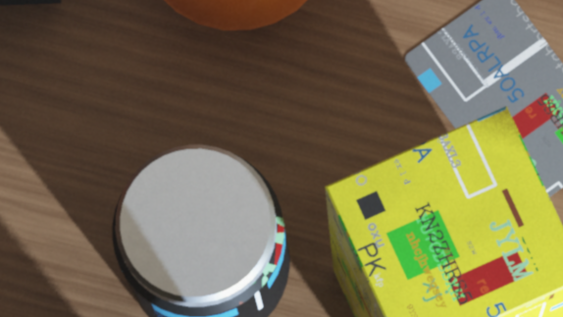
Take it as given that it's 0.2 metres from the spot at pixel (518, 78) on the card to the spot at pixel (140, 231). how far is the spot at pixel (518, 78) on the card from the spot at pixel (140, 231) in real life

0.2 metres

